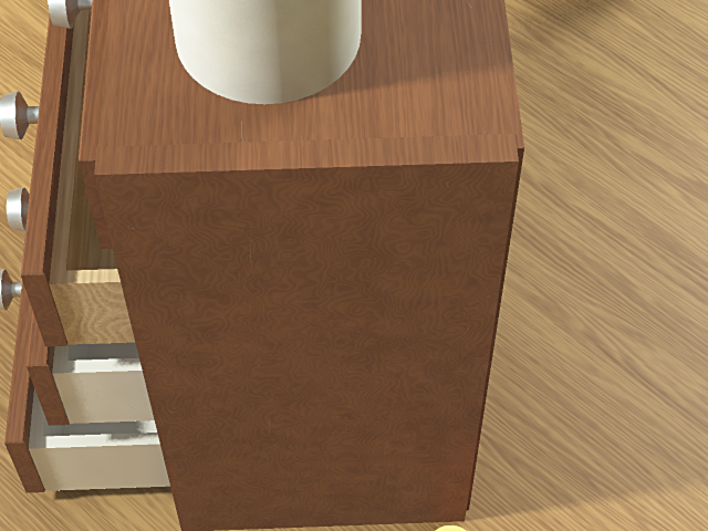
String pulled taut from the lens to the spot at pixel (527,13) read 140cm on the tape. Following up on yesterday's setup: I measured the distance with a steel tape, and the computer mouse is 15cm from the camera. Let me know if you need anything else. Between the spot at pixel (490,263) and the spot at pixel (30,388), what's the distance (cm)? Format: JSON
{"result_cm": 40.5}
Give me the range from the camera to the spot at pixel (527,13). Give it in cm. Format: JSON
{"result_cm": 140}
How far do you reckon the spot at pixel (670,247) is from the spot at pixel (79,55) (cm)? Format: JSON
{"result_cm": 55}
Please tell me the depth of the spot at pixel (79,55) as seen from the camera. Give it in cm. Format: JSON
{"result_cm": 96.7}
